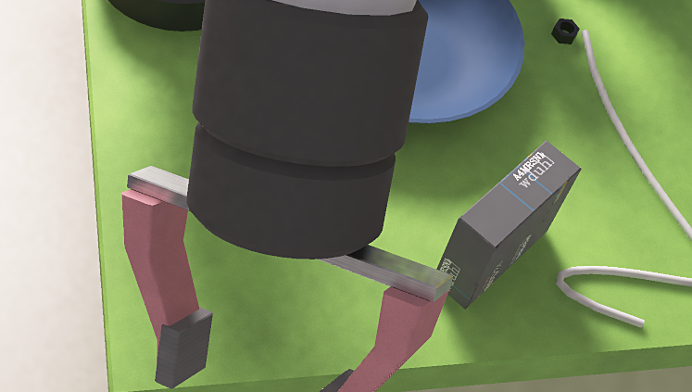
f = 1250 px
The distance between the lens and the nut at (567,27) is 0.89 metres.
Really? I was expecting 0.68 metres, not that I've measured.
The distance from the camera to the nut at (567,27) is 0.89 metres.
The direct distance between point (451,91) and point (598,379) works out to 0.73 metres.
